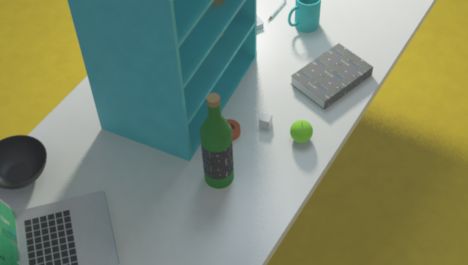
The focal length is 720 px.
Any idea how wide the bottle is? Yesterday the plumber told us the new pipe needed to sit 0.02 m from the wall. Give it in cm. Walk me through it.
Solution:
Depth ≈ 170.1 cm
Endpoints: (201, 141), (231, 139)
Apparent size = √((231 − 201)² + (141 − 139)²) = 30 px
Physical size = depth × apparent size ÷ focal length = 170.1 × 30 ÷ 720 = 7.1 cm
